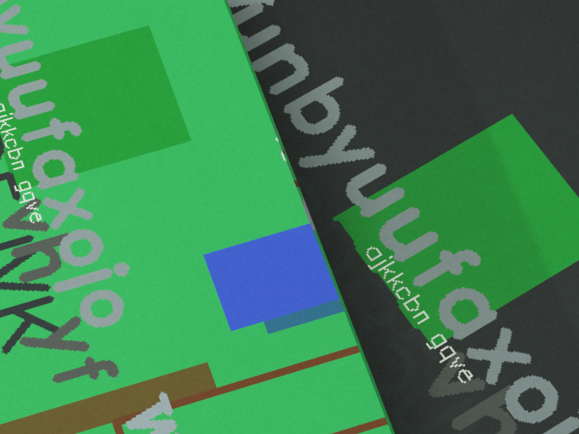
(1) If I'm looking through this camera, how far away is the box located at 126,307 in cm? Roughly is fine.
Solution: 55 centimetres
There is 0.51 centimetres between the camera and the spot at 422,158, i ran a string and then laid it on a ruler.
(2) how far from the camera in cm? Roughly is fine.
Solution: About 61 centimetres, going by the photo. Is 0.51 centimetres a typo?
